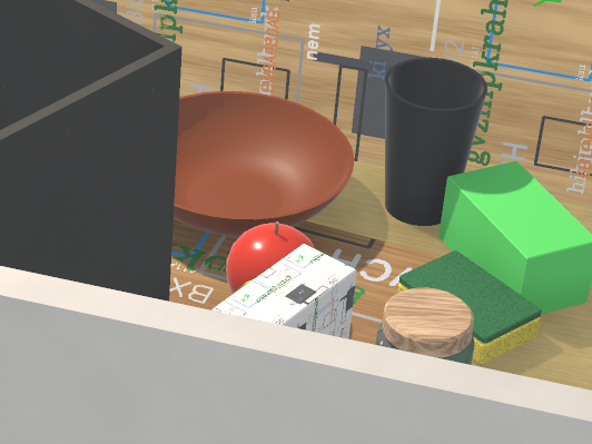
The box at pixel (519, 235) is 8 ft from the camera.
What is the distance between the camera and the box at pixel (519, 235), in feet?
8 ft
